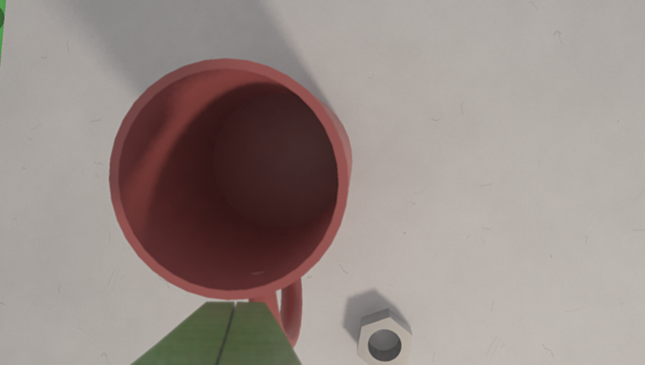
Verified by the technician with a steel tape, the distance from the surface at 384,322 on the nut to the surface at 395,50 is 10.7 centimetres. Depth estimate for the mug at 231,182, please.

21.3 centimetres

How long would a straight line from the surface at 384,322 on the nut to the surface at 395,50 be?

10.7 centimetres

